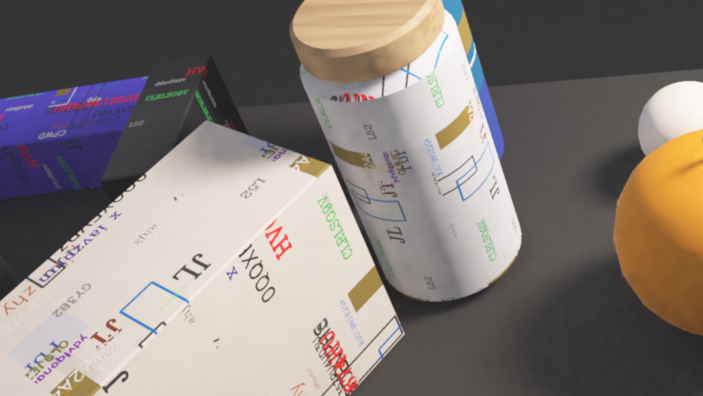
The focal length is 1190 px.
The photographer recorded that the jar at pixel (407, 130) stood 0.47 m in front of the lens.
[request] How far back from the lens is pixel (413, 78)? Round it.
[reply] 0.46 m
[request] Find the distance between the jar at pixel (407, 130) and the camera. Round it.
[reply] 0.47 m
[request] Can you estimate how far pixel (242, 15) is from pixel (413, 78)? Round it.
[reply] 1.91 m
